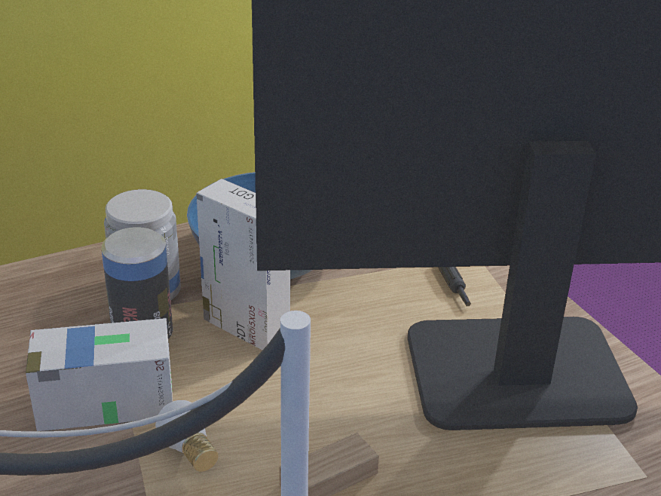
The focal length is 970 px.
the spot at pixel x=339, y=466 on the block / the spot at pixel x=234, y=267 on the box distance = 25 centimetres
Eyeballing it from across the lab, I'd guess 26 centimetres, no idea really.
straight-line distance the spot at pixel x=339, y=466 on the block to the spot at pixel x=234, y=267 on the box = 25 centimetres
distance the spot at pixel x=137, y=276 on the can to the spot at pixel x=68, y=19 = 48 centimetres
